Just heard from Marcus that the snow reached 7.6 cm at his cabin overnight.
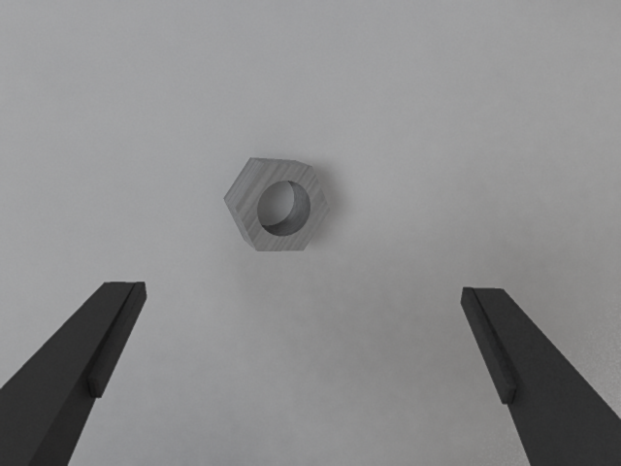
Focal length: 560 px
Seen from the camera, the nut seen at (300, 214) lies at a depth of 17.2 cm.
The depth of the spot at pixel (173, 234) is 16.6 cm.
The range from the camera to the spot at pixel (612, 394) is 26.9 cm.
